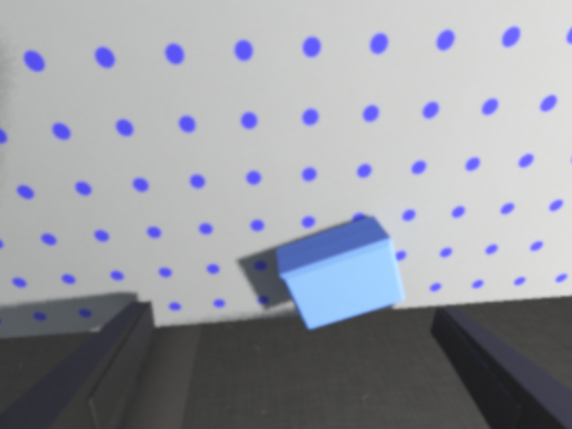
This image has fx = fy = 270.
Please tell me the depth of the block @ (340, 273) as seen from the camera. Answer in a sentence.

The depth is 9 centimeters.

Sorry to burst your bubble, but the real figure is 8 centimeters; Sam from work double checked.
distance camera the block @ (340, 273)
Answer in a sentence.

The depth is 8 centimeters.

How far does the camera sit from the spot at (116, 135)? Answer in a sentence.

The camera is 7 centimeters from the spot at (116, 135).

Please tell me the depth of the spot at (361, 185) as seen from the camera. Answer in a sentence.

The camera is 8 centimeters from the spot at (361, 185).

